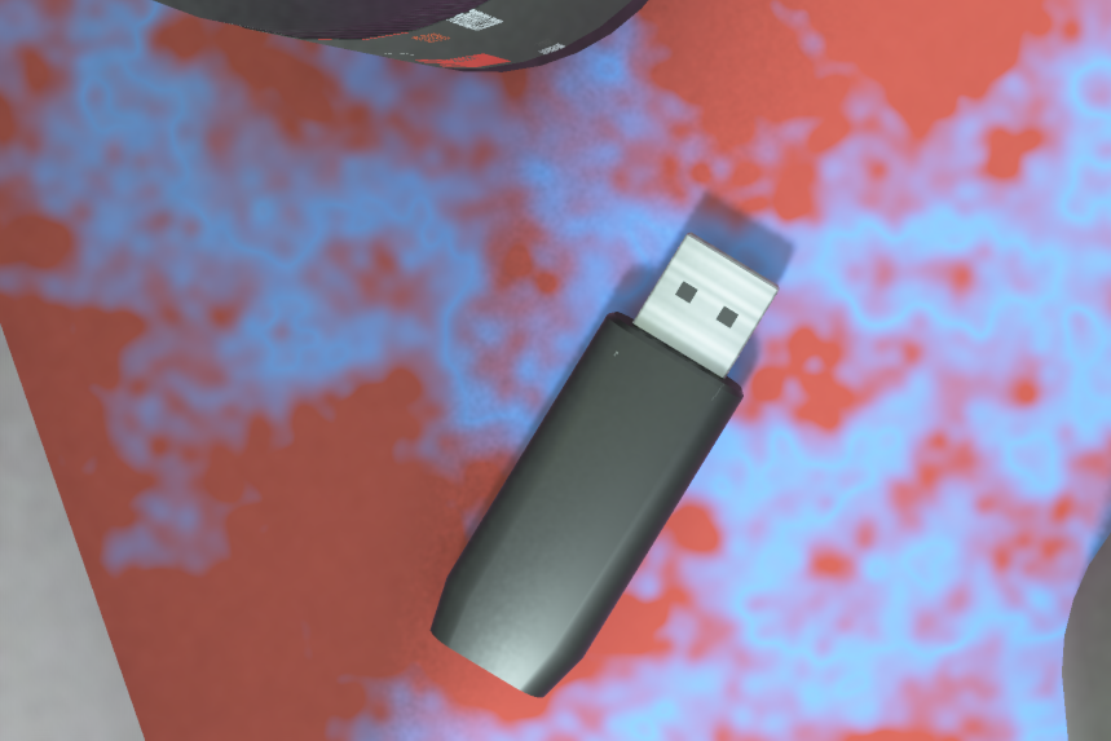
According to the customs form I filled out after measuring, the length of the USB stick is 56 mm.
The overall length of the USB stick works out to 56 mm.
